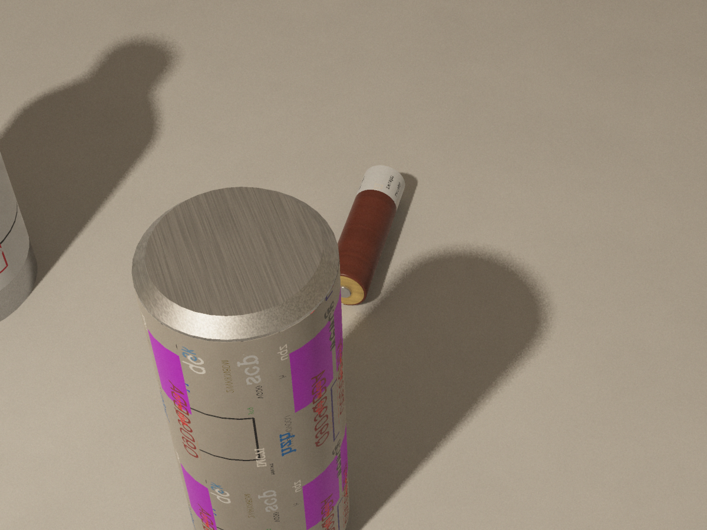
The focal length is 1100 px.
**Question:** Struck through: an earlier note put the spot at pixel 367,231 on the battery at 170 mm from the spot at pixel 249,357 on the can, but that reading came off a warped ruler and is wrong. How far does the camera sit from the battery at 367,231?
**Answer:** 445 mm

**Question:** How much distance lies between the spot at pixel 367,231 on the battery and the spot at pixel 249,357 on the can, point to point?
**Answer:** 181 mm

